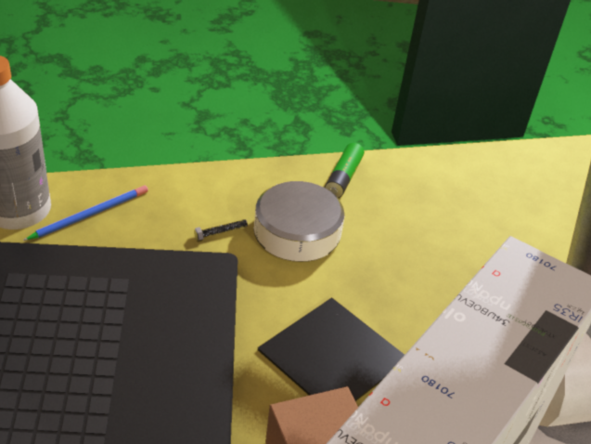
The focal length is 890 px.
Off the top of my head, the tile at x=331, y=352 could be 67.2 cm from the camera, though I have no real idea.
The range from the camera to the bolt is 86.6 cm.
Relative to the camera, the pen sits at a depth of 88.4 cm.
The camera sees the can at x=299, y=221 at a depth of 83.6 cm.
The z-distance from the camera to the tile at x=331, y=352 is 77 cm.
